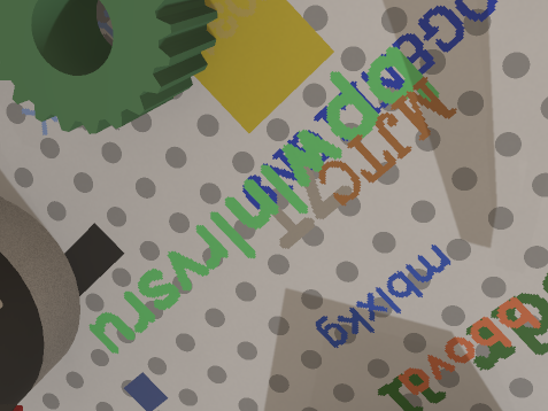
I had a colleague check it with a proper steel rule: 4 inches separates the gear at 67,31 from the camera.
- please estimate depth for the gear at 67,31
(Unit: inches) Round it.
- 4 inches.
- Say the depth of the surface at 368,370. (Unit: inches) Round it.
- 5 inches.
